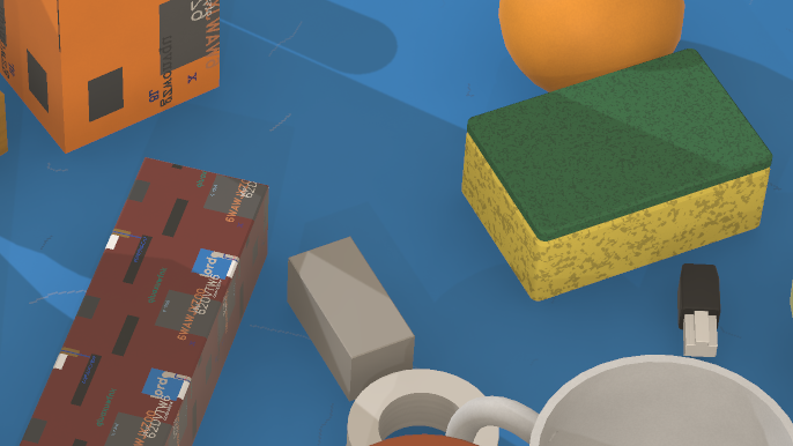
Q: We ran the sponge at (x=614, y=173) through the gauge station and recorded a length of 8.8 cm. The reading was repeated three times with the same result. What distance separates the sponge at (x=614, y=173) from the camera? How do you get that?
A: Actual span: about 8.8 cm (as stated)
Edge pixels: (479, 217), (751, 127)
Span in the image = sqrt((751 - 479)^2 + (217 - 127)^2) = 287 px
Focal length: about 3350 px
Distance = focal length * actual span / span in the image = 3350 * 8.8 / 287 = 102.7 cm
